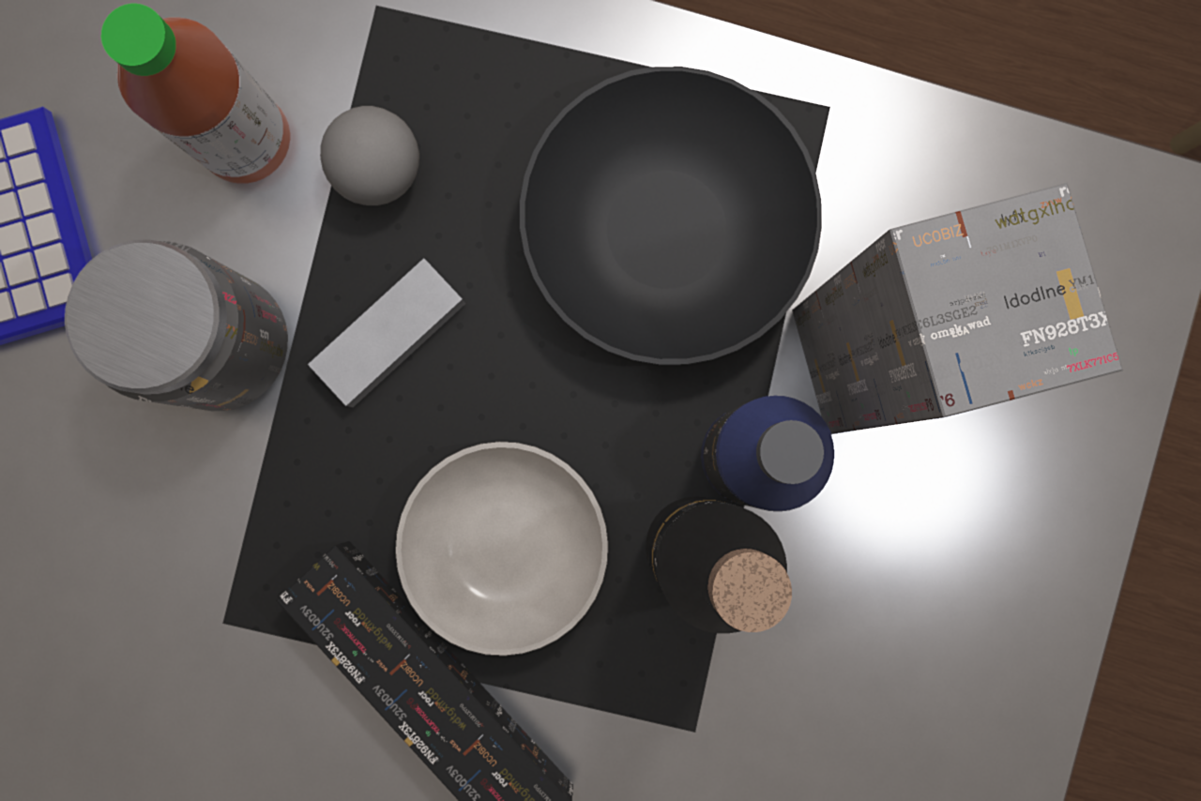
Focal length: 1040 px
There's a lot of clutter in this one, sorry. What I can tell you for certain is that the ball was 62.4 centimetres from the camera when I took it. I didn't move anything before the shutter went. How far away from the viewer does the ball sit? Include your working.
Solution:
Distance = 62.4 cm, as given
There's nothing to calculate: the depth is 62.4 cm.
